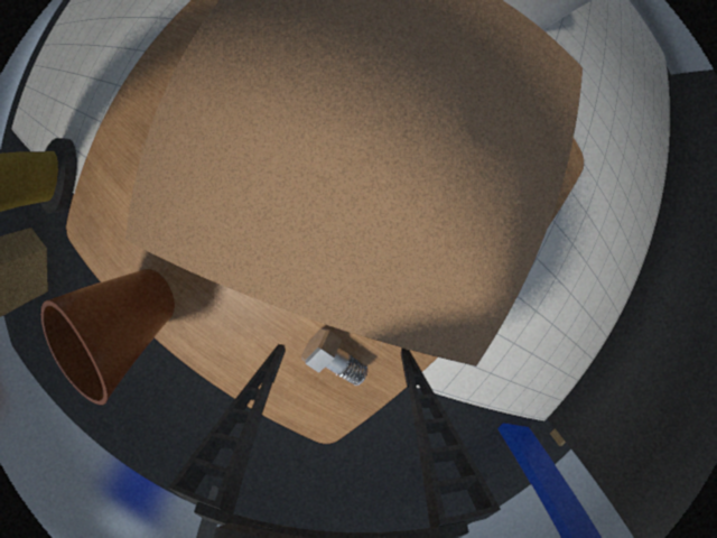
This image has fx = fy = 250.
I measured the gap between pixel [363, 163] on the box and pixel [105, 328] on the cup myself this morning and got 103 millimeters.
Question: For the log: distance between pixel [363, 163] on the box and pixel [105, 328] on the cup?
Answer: 103 millimeters.

